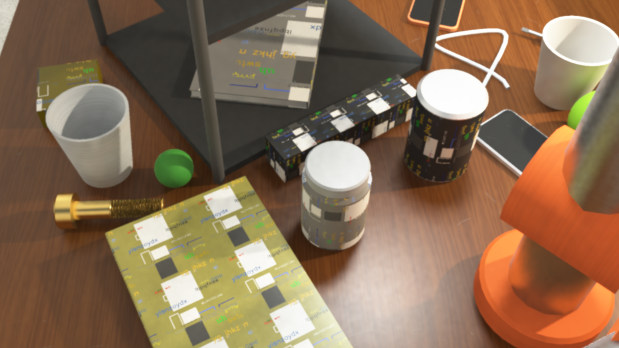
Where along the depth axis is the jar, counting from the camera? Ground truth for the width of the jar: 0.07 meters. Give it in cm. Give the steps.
True size = 7.0 cm (given)
Endpoints: (301, 192), (368, 198)
Size in pixels = √((368 - 301)² + (198 - 192)²) = 67 px
Focal length ≈ 660 px
Depth = focal length × true size / size in pixels = 660 × 7.0 / 67 = 69.0 cm
